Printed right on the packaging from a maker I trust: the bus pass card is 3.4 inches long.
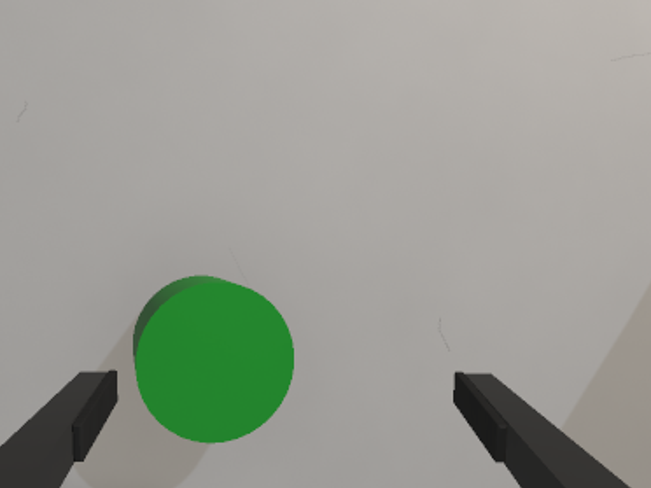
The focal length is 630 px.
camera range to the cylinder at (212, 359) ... 7.4 inches
